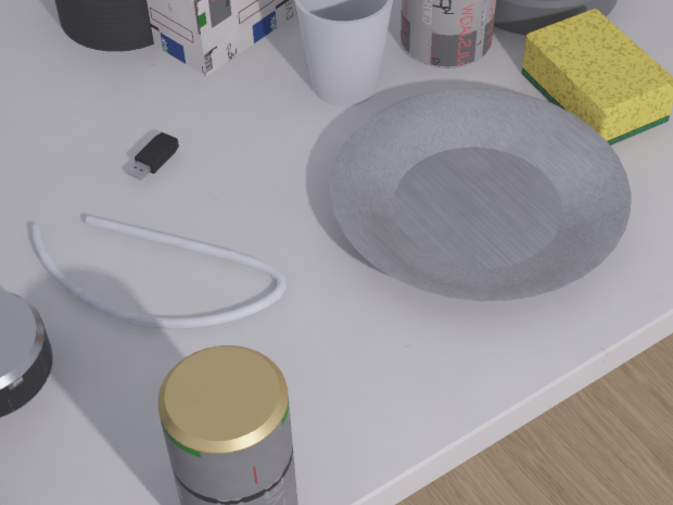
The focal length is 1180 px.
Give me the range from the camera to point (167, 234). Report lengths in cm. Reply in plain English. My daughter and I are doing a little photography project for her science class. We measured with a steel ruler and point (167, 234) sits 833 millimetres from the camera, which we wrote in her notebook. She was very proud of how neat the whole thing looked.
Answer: I'll go with the given 83.3 cm.
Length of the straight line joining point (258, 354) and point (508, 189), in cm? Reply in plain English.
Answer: I get 30.7 cm.
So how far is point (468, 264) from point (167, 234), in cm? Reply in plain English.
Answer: Straight line: 21.2 cm.
